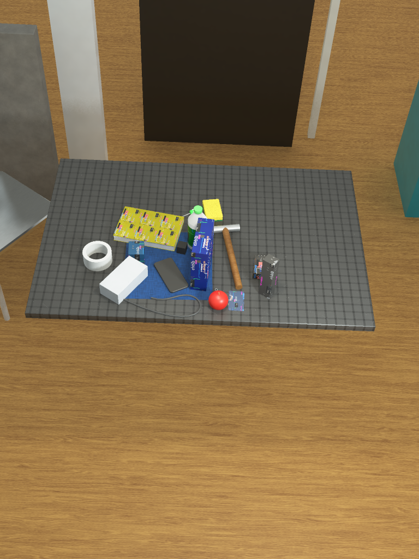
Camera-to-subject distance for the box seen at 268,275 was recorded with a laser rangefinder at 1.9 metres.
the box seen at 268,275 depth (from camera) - 1.9 metres.
